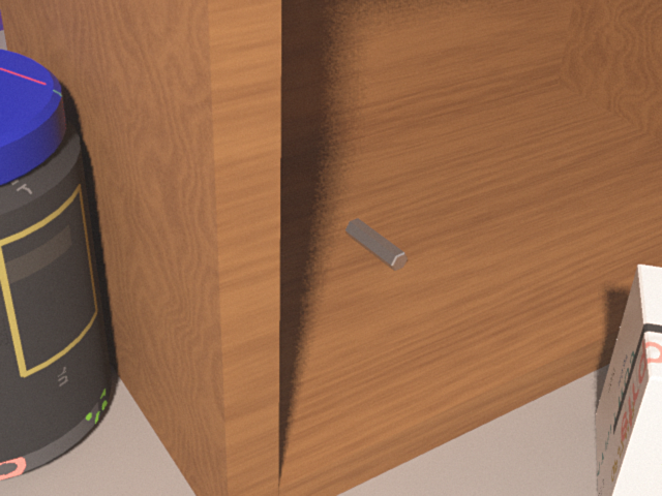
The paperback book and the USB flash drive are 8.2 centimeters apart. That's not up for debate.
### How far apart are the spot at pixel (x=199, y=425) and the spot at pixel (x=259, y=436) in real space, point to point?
Approx. 2.2 centimeters.

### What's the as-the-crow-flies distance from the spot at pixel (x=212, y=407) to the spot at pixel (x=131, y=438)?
Approx. 7.7 centimeters.

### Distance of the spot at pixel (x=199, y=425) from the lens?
Approx. 28.7 centimeters.

